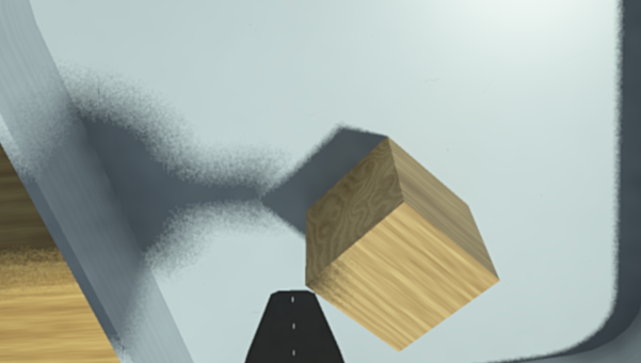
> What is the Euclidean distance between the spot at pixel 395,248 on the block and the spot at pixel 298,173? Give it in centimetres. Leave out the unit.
4.3
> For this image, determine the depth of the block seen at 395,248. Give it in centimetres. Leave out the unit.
14.7
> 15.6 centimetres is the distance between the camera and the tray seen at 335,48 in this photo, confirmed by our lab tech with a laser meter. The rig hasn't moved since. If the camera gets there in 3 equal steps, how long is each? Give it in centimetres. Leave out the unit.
5.2
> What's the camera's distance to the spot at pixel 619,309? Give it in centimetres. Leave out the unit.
20.4
